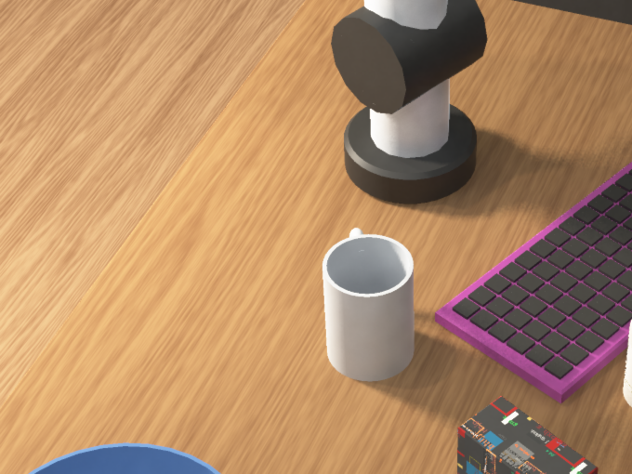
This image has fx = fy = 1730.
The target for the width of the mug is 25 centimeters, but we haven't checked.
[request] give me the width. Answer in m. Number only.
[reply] 0.07
